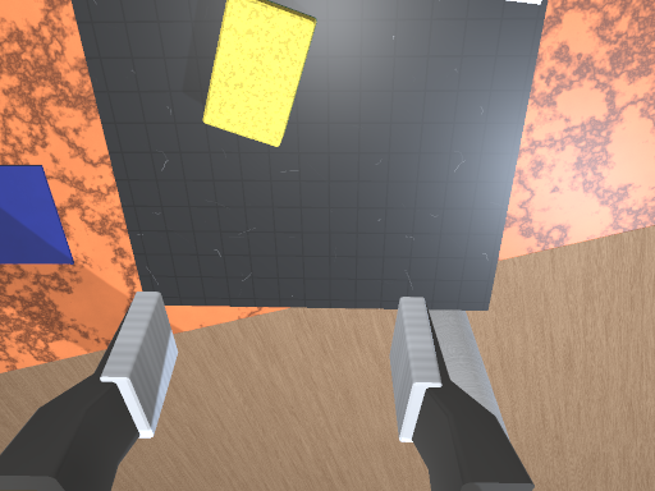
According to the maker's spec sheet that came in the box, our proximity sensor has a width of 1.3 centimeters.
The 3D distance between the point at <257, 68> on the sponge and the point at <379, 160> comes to 12.9 centimeters.
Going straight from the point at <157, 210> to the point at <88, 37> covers 15.1 centimeters.
